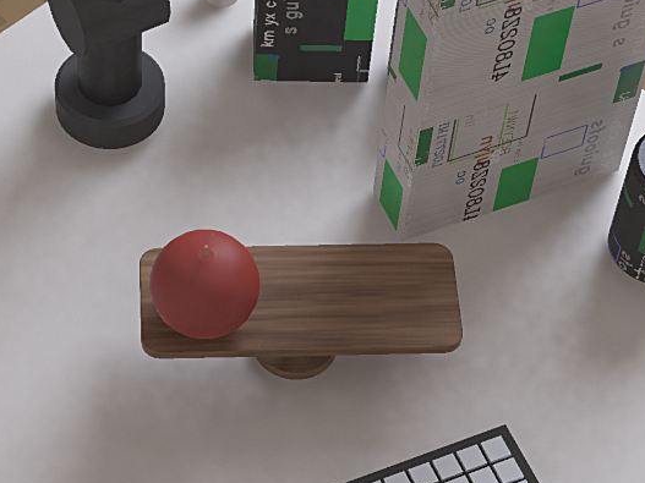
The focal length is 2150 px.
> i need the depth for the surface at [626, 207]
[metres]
Roughly 1.6 m.
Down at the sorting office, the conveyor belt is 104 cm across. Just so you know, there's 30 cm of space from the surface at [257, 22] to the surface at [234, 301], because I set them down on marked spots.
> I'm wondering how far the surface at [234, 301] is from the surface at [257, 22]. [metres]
0.3 m.
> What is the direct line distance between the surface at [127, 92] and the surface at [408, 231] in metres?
Roughly 0.24 m.
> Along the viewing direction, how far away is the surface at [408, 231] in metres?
Roughly 1.67 m.
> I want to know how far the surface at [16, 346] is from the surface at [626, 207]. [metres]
Roughly 0.47 m.
